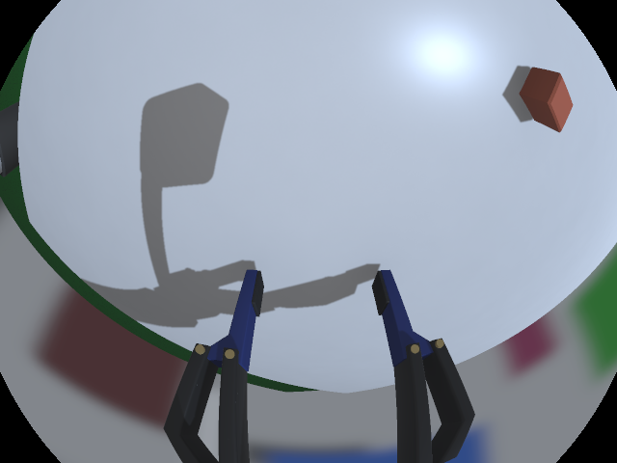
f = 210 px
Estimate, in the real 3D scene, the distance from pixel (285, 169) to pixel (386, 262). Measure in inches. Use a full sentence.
From pixel (285, 169) to pixel (386, 262) it is 3.4 inches.
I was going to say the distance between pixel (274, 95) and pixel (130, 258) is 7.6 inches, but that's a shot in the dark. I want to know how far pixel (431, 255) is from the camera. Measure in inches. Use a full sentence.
The distance from the camera to pixel (431, 255) is 4.9 inches.
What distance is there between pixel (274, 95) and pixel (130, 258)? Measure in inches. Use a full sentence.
A straight line from pixel (274, 95) to pixel (130, 258) would be 7 inches long.
